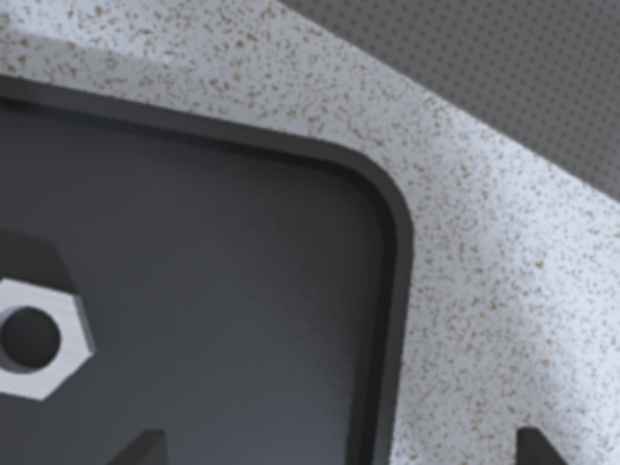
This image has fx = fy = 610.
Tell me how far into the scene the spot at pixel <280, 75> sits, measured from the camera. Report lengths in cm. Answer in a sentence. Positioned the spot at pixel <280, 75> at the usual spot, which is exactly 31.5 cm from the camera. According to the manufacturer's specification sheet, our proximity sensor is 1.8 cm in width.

The camera is 31.5 centimetres from the spot at pixel <280, 75>.

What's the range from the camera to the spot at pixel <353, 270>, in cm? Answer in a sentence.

That's 30.9 centimetres.

